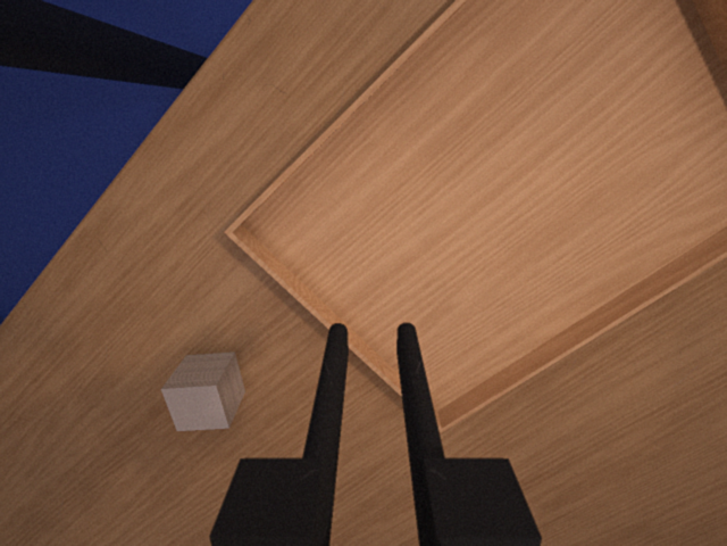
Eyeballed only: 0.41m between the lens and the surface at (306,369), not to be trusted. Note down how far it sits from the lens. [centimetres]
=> 32.4
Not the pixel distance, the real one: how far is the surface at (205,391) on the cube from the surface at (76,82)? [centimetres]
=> 121.3
